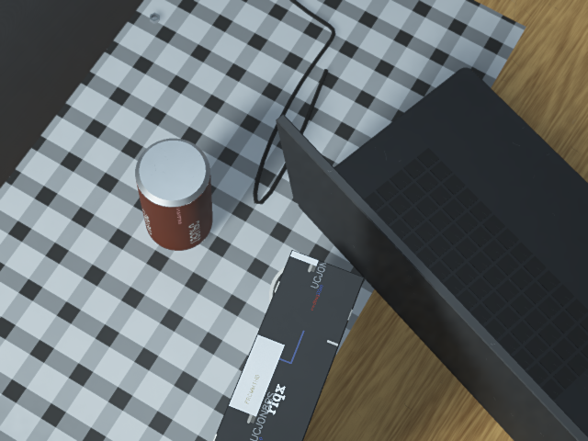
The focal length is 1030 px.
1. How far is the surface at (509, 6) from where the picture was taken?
around 113 cm
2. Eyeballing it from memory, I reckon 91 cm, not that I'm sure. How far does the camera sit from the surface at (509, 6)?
around 113 cm
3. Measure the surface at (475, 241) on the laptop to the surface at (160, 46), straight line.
around 38.7 cm
